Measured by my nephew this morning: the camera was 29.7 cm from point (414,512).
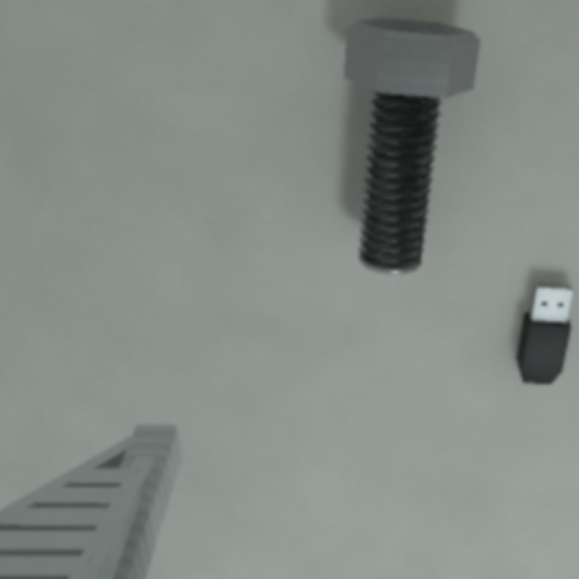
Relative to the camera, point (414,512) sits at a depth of 29.7 cm.
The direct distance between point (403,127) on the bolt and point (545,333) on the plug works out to 8.8 cm.
